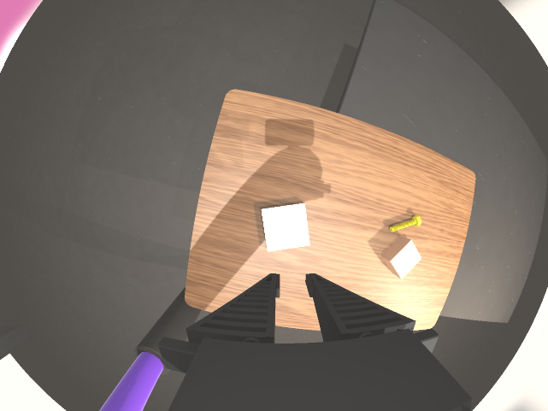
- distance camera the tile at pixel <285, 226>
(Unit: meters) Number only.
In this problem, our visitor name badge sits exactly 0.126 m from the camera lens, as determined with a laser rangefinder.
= 0.335
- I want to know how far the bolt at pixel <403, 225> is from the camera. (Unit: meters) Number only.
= 0.337
